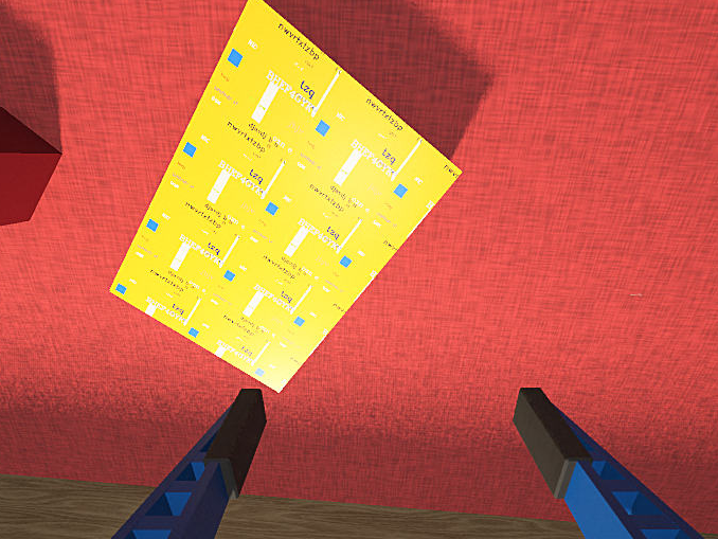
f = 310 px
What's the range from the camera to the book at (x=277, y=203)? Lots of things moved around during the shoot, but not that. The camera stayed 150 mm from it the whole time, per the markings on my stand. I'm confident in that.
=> 150 mm
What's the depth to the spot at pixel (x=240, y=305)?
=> Approx. 170 mm
